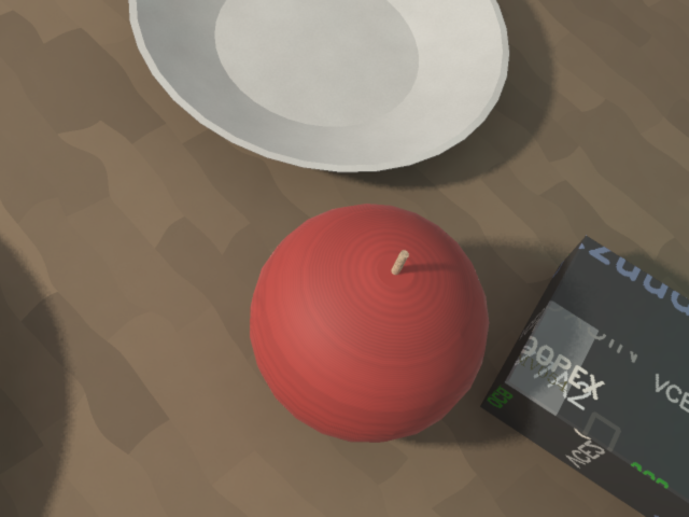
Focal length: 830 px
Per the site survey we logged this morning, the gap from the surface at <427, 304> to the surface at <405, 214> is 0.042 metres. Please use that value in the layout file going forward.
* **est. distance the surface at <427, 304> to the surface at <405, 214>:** 0.042 metres.
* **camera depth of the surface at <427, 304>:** 0.298 metres.
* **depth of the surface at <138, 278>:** 0.375 metres.
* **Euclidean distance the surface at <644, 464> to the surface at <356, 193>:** 0.183 metres.
